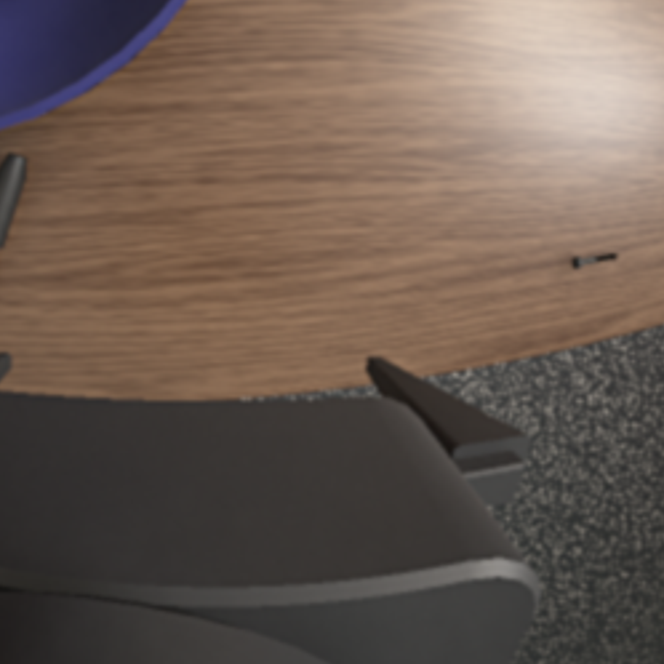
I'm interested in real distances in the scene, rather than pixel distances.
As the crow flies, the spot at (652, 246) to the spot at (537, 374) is 86.1 centimetres.
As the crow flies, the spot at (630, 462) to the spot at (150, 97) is 146.1 centimetres.
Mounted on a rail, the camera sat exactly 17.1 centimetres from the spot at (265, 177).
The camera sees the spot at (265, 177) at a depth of 17.1 centimetres.
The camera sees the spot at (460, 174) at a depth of 18.8 centimetres.
